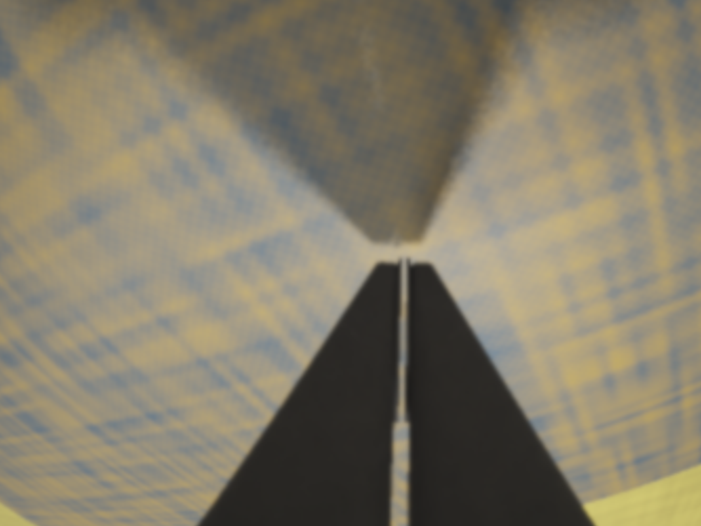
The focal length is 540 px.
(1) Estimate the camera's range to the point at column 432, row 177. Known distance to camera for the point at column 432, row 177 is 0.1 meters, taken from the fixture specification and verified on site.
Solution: 0.1 meters
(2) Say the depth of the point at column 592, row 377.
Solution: About 0.138 meters
